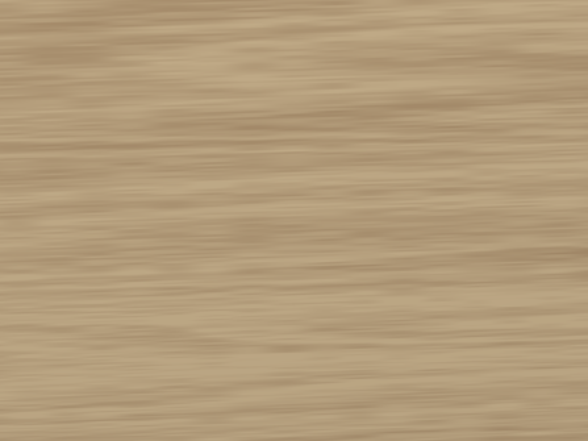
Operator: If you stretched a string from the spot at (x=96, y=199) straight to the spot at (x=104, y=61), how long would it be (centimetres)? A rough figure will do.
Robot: 5
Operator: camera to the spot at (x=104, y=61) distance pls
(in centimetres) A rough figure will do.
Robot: 53
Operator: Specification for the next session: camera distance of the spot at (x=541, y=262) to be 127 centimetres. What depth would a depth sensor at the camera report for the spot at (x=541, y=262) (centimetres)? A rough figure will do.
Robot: 58
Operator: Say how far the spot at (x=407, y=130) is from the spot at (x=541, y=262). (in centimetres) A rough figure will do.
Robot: 7
